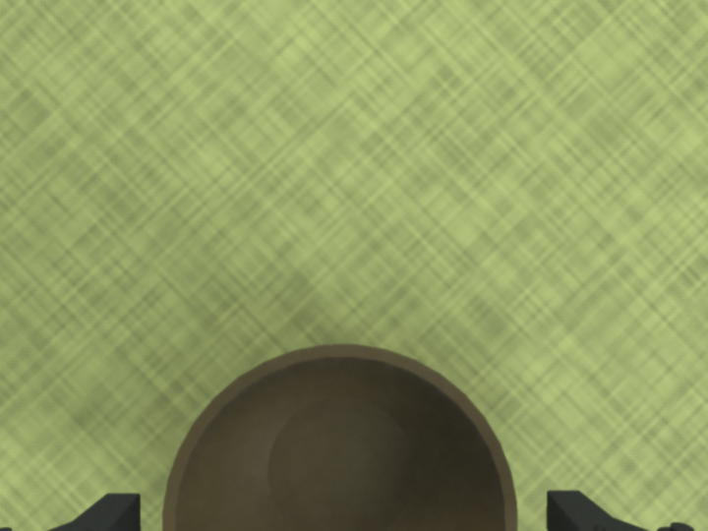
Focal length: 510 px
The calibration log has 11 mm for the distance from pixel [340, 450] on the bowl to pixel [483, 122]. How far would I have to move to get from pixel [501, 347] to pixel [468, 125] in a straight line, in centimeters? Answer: 6.9 centimeters
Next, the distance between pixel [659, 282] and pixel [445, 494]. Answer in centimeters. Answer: 9.2 centimeters
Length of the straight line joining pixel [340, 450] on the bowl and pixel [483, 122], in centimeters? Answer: About 10.9 centimeters, going by the photo. Is 11 mm a typo?
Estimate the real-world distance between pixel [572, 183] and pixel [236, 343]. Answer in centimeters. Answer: 11.5 centimeters
